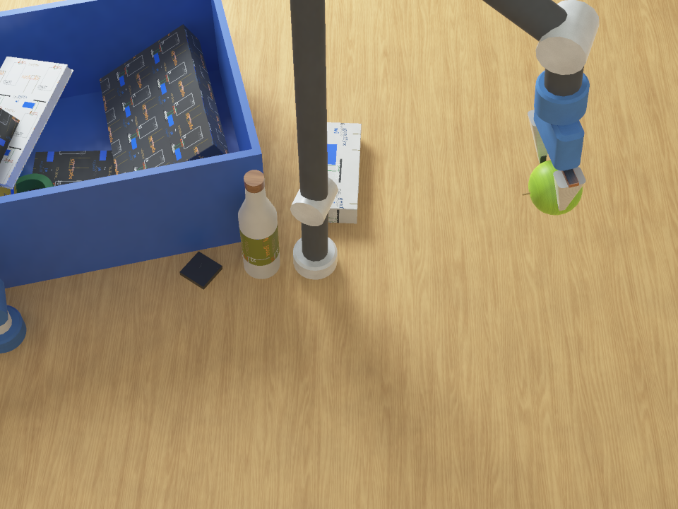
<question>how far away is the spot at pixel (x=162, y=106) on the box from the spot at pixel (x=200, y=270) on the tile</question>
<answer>1 foot.</answer>
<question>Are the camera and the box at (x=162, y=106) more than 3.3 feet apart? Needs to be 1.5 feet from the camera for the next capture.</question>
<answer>Yes.</answer>
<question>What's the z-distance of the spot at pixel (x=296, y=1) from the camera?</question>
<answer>4.1 feet.</answer>
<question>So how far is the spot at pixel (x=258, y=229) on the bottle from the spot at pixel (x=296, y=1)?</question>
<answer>1.5 feet.</answer>
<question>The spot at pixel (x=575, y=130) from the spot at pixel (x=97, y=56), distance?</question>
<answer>3.2 feet.</answer>
